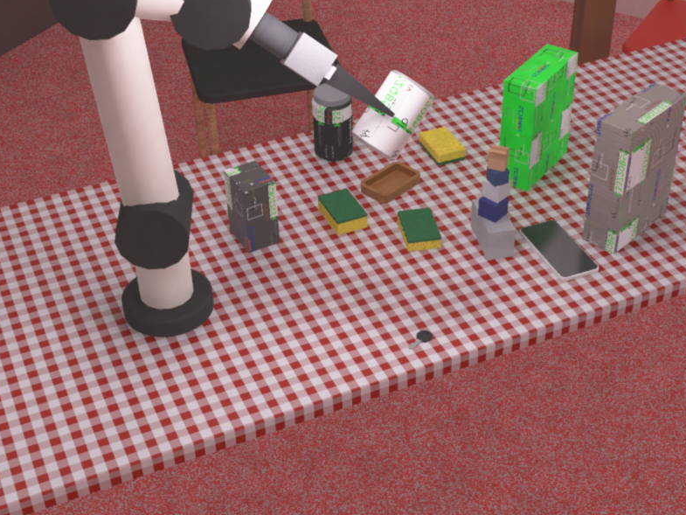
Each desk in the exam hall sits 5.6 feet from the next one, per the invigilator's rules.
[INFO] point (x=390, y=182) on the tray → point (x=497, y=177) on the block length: 1 foot
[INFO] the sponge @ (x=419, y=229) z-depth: 6.3 feet
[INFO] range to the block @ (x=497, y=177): 6 feet
